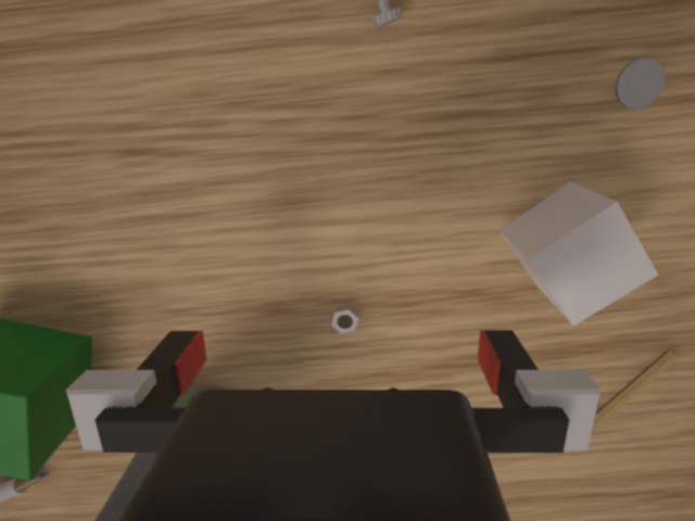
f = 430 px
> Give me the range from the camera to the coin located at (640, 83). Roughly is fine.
The coin located at (640, 83) is at a depth of 18 cm.
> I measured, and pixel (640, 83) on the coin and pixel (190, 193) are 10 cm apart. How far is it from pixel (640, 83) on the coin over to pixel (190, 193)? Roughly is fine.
Straight-line distance, pixel (640, 83) on the coin to pixel (190, 193): 10 cm.
